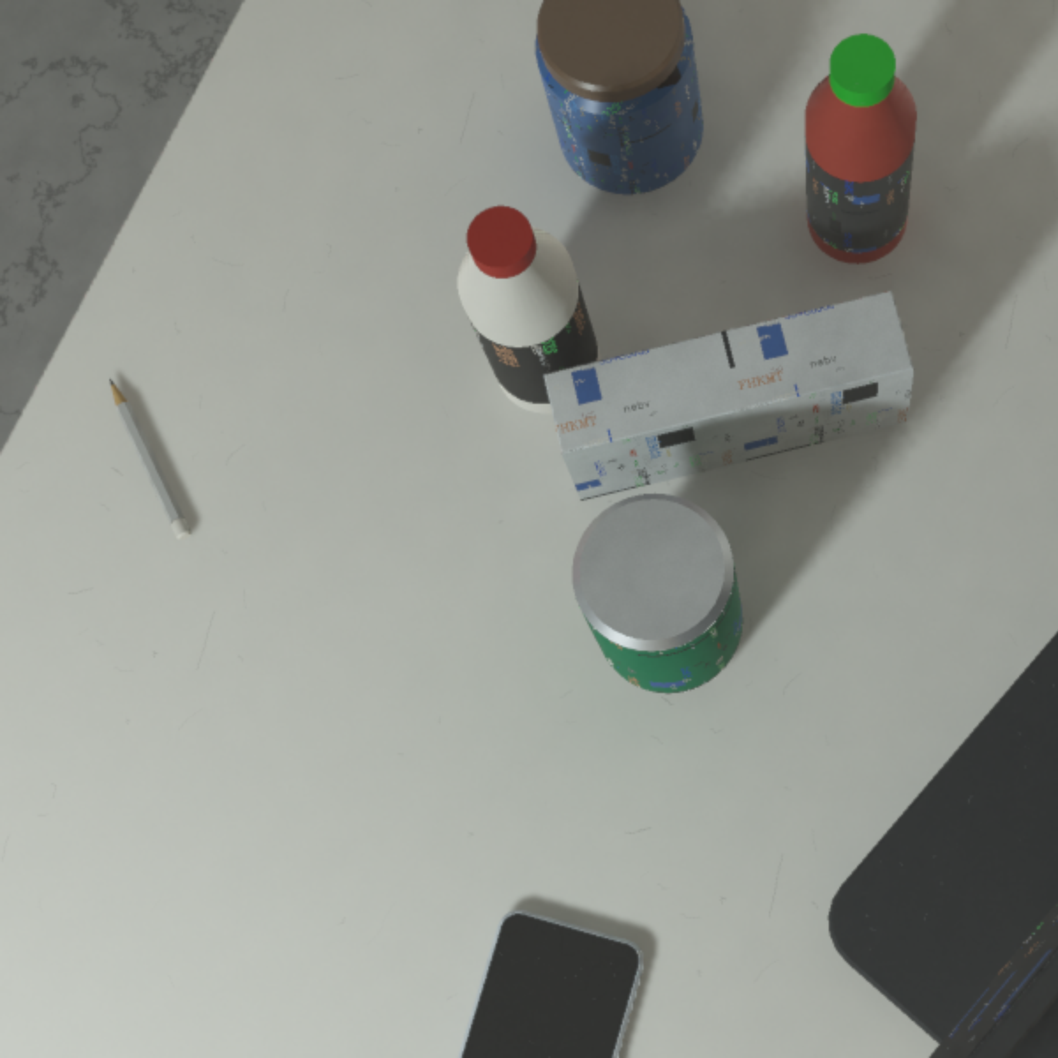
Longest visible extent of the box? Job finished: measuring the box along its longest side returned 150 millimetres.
150 millimetres
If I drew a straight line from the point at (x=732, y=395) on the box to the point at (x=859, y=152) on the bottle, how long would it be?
112 millimetres
